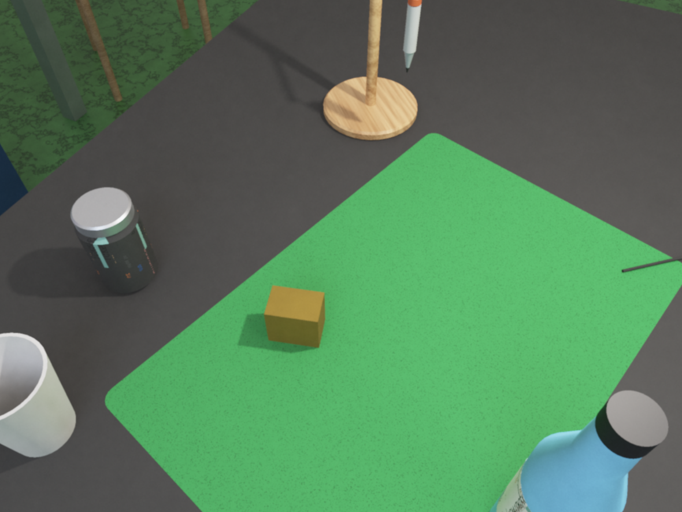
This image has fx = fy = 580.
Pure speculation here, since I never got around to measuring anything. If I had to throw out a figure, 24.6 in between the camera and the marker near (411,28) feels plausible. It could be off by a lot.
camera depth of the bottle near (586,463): 12.7 in
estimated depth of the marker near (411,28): 24.7 in
